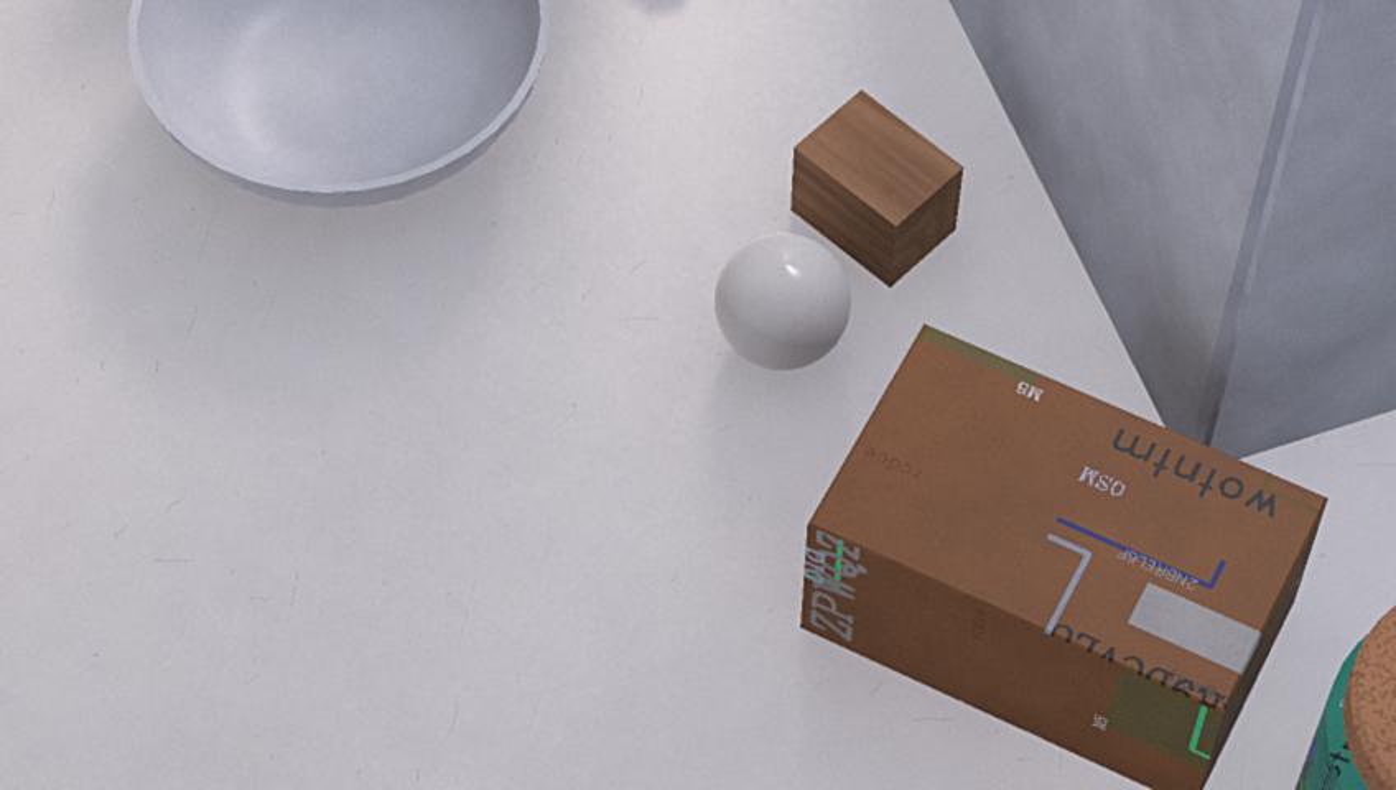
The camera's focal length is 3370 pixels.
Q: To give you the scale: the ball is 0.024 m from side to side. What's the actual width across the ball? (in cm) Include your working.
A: True size = 2.4 cm (your figure)
No estimate is needed, so the answer is 2.4 cm.
